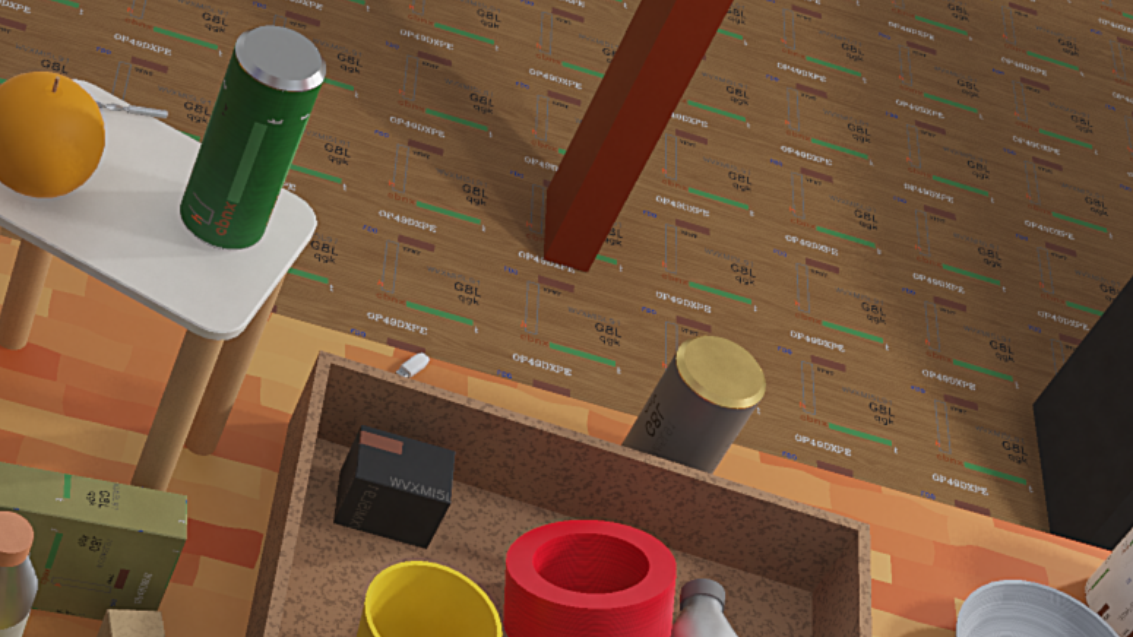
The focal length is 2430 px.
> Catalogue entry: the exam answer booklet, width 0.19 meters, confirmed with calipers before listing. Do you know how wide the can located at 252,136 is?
~0.05 meters
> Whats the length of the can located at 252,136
~0.14 meters
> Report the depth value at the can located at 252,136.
~1.37 meters
